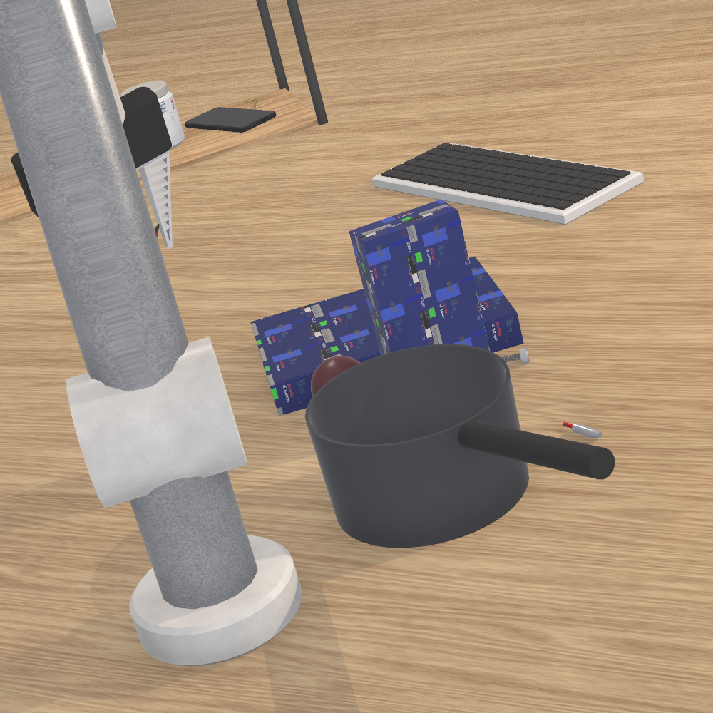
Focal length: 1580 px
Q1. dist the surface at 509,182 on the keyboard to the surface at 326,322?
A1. About 411 mm apart.

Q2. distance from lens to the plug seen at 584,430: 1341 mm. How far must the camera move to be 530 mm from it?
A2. That would be 811 mm.

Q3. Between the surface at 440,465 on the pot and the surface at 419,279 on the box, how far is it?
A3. It comes to 221 mm.

